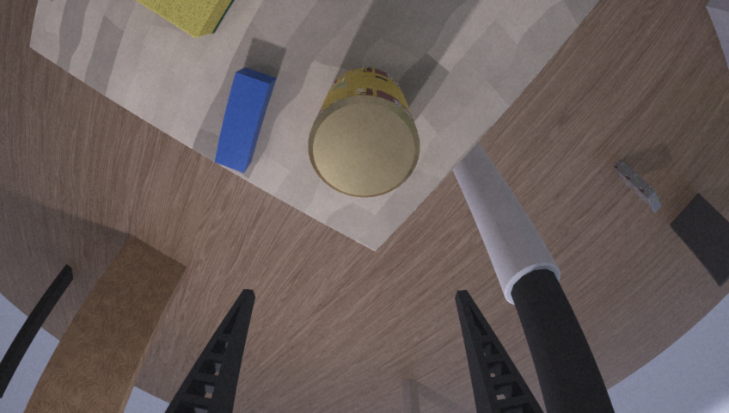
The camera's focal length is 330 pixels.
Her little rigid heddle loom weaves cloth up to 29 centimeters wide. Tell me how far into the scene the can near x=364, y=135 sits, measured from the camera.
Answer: 20.1 centimeters or so.
